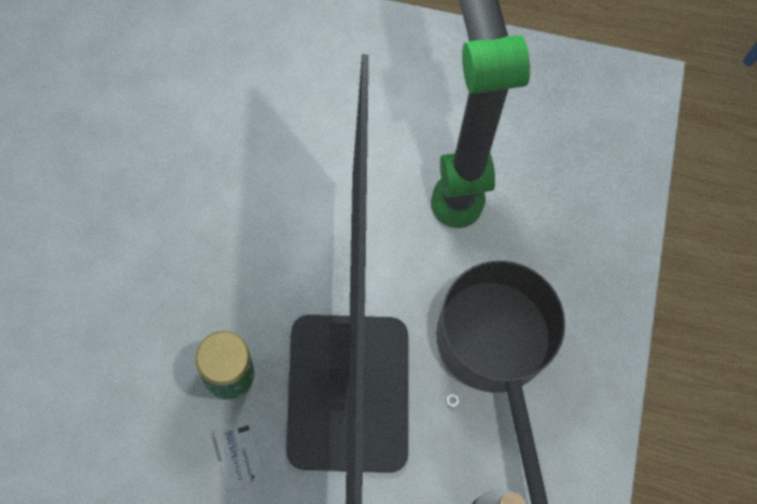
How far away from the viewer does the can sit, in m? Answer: Approximately 1.41 meters.
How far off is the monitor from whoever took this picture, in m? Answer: Approximately 1.51 meters.
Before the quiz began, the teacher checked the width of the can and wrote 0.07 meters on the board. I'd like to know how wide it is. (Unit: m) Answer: 0.07 meters.
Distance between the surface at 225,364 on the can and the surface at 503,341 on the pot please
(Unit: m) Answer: Approximately 0.41 meters.
